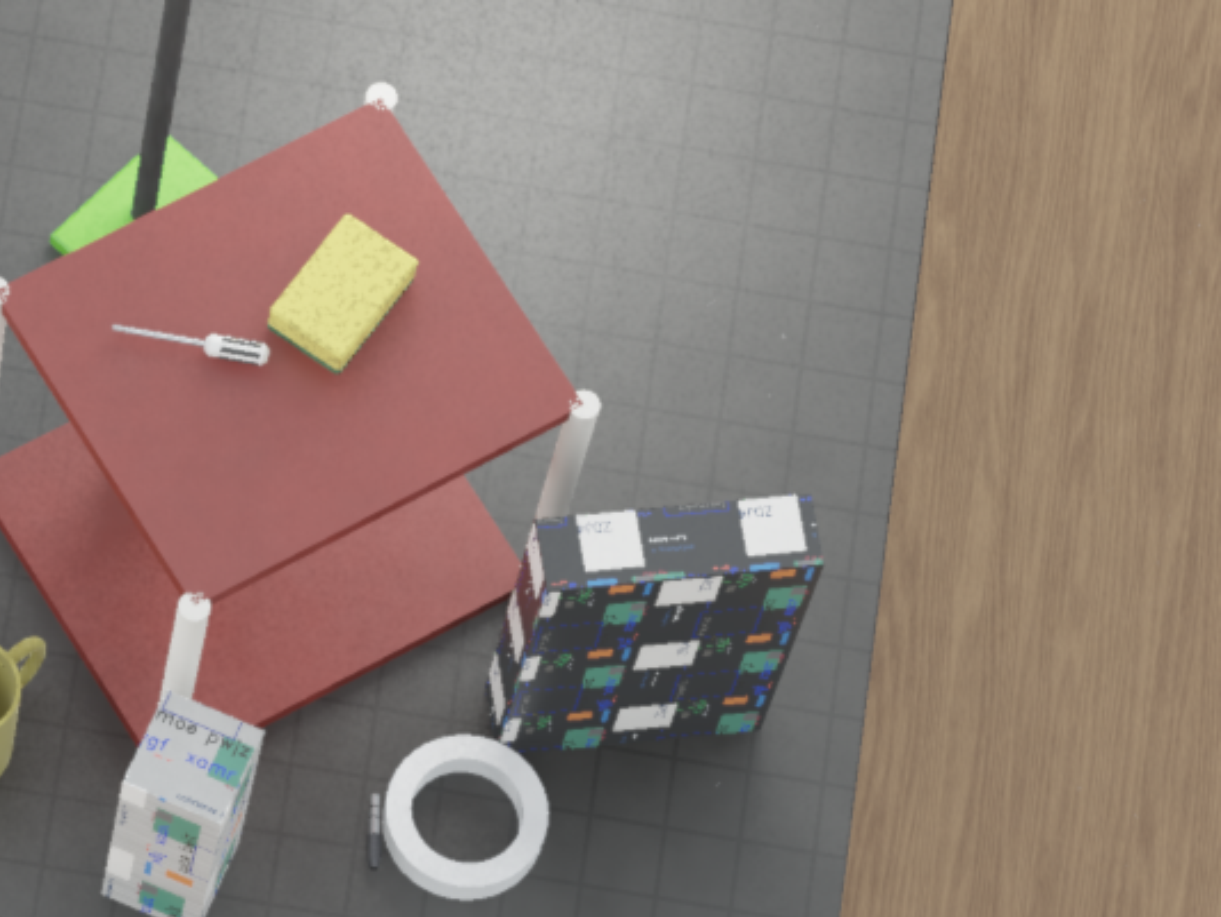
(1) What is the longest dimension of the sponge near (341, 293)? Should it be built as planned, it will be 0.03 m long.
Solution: 0.09 m
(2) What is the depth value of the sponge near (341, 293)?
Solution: 4.94 m
